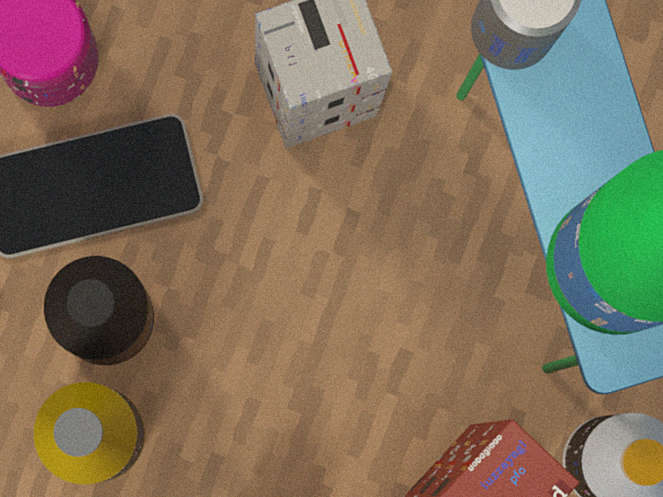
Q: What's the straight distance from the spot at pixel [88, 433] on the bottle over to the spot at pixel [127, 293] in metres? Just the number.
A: 0.12
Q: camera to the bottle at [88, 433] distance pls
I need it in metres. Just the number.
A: 1.55
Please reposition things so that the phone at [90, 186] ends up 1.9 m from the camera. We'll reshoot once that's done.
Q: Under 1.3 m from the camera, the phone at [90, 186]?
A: no
